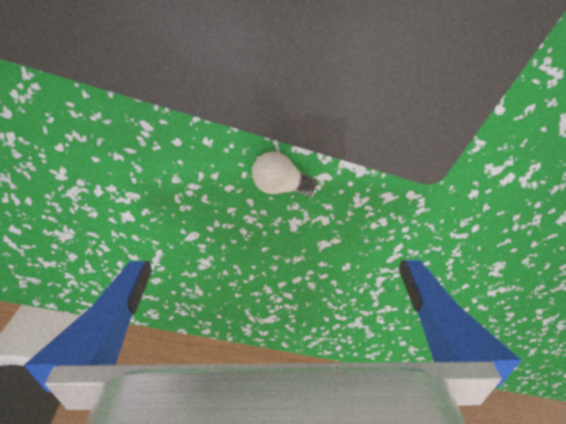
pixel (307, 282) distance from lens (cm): 27
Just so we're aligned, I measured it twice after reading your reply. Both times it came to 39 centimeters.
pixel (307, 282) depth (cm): 39
